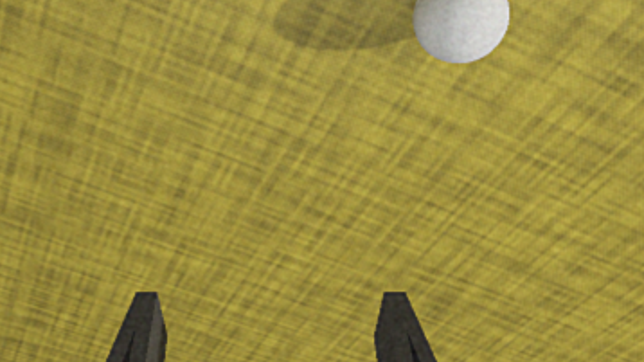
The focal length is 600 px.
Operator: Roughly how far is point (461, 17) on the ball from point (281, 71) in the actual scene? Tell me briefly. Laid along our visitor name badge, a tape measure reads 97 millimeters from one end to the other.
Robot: Close to 73 millimeters.
